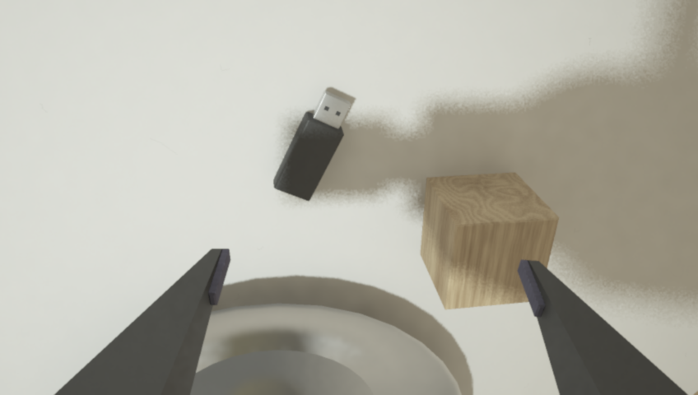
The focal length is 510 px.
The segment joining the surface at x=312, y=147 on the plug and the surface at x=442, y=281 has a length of 8.2 cm.
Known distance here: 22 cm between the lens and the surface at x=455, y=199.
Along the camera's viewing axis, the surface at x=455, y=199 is 22 cm out.
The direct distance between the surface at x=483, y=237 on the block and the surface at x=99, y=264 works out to 17.6 cm.
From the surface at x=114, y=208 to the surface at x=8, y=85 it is 6.3 cm.
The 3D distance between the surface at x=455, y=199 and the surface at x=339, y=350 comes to 11.2 cm.
